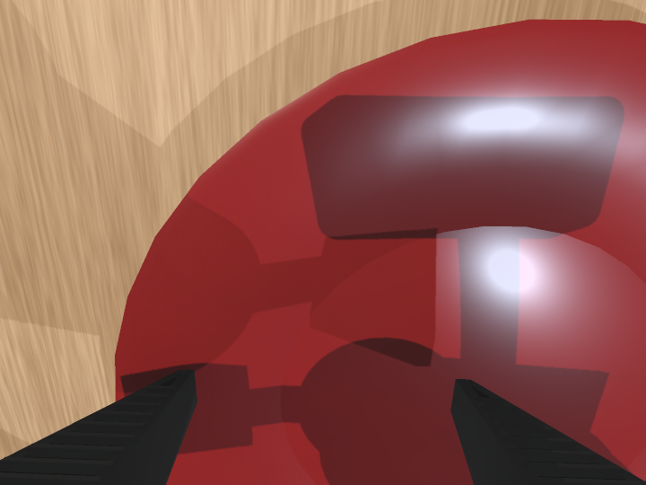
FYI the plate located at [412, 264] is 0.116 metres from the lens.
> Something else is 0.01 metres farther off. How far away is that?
0.126 metres
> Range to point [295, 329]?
about 0.124 metres
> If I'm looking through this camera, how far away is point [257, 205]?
about 0.099 metres
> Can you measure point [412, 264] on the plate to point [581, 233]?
about 0.05 metres
